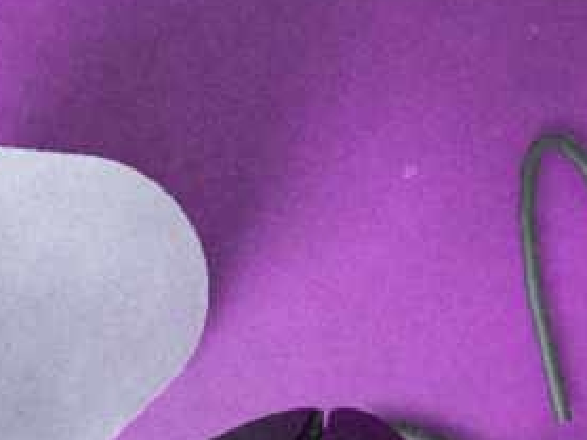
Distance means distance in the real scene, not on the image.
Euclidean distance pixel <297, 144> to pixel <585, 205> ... 3.2 inches
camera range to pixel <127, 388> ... 4.8 inches
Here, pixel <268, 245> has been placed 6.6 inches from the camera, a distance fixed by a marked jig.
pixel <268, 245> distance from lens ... 6.6 inches
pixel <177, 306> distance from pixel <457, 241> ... 3 inches
